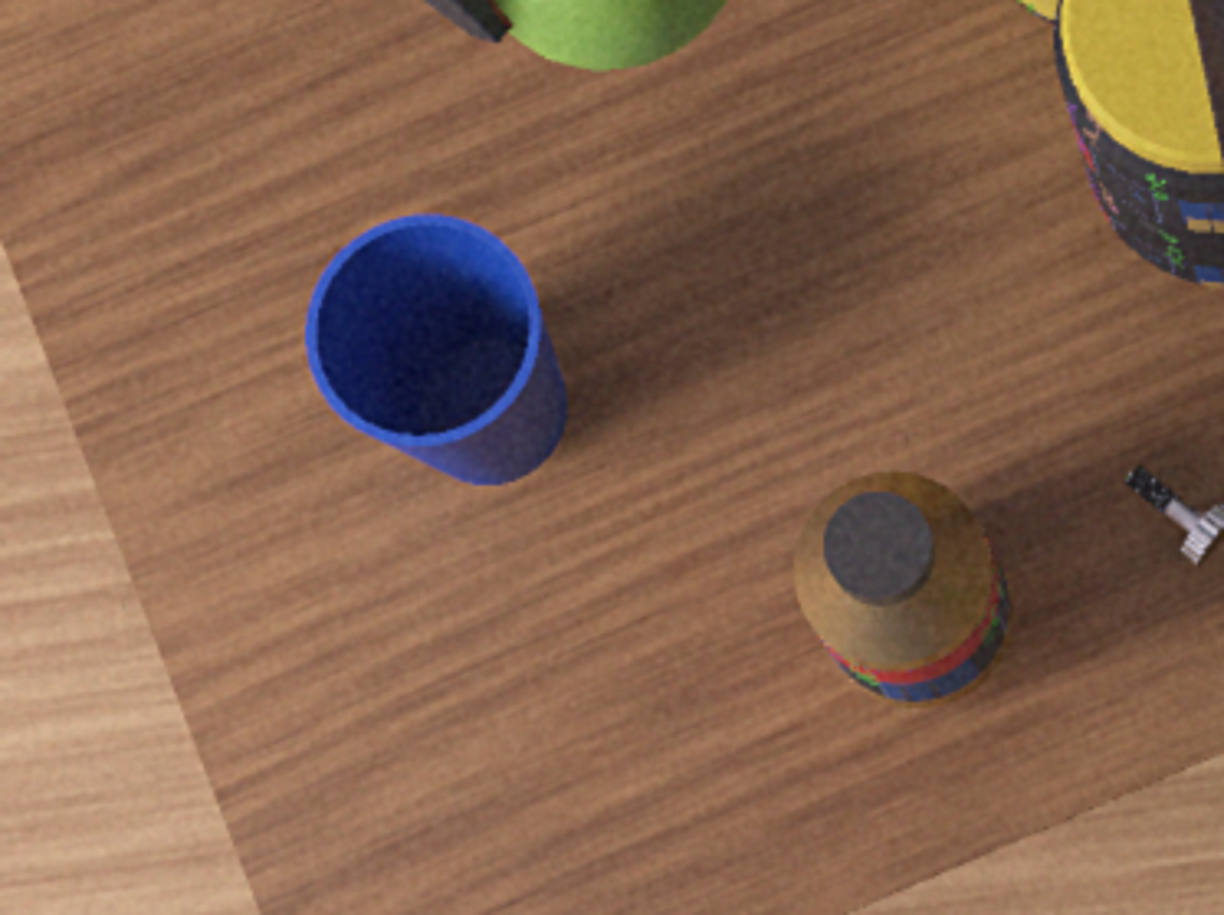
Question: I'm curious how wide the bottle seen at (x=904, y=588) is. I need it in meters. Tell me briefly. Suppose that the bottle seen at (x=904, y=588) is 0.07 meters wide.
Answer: Using the given value, 0.07 meters.

